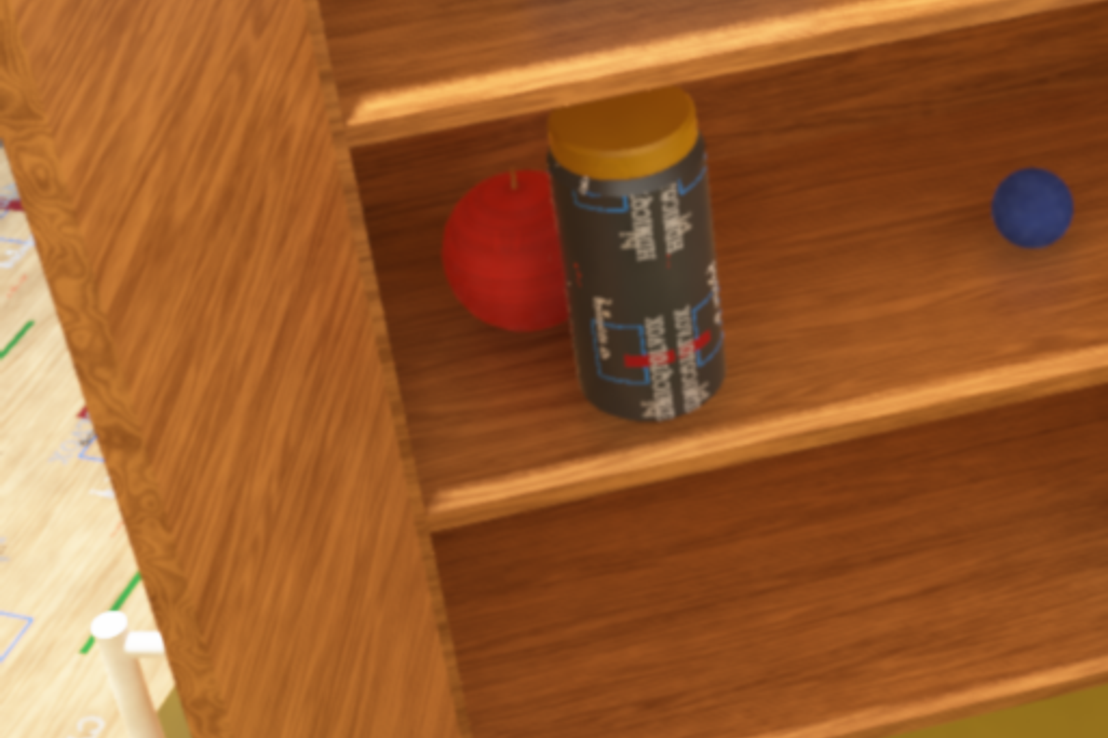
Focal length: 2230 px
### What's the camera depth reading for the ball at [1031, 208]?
~107.6 cm

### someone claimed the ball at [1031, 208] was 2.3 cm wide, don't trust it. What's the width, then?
~3.8 cm

